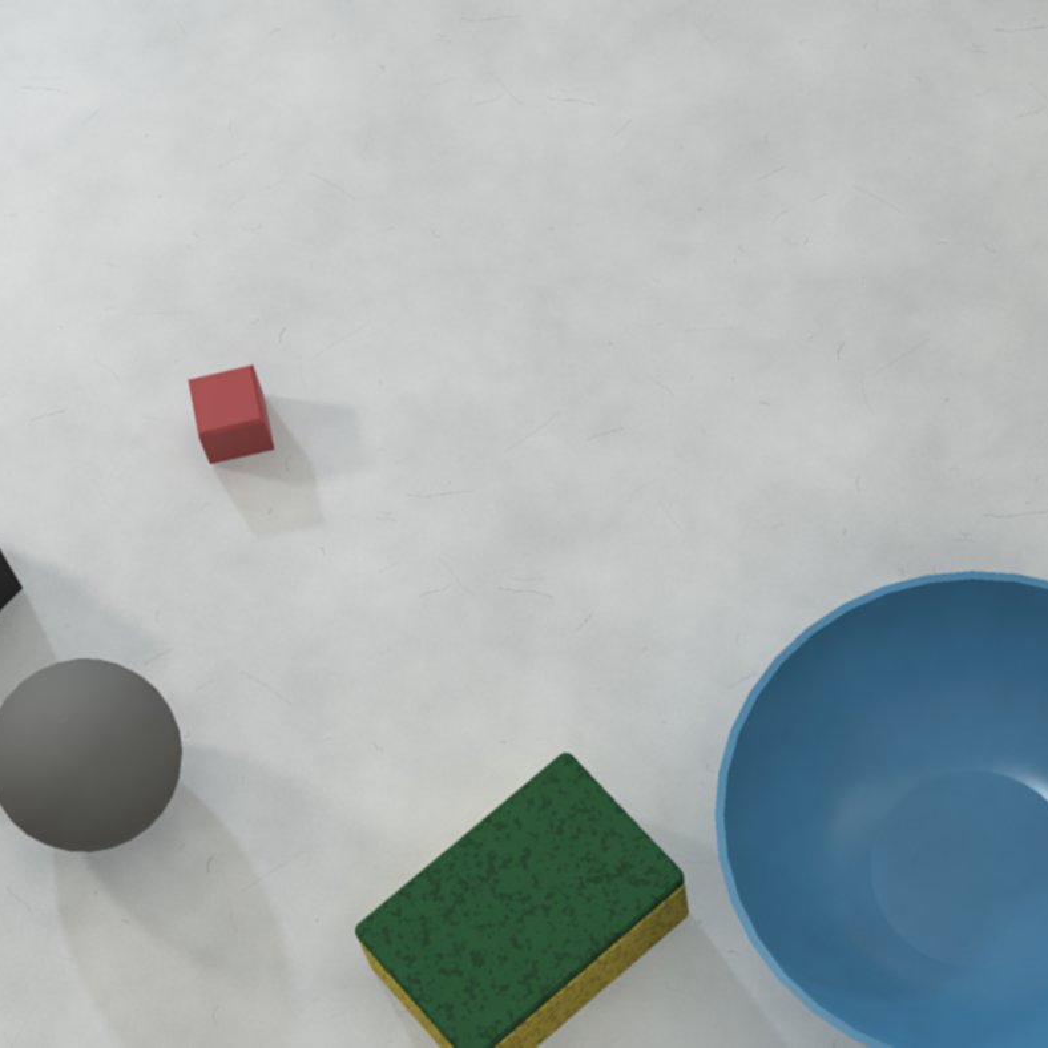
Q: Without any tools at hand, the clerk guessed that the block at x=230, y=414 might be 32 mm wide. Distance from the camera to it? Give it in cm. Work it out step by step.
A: Real size ≈ 2.6 cm
Edge pixels: (195, 422), (265, 406)
Apparent size = √((265 - 195)² + (422 - 406)²) = 72 px
Focal length ≈ 3000 px
Depth = focal length · real size / apparent size = 3000 · 2.6 / 72 = 108.3 cm
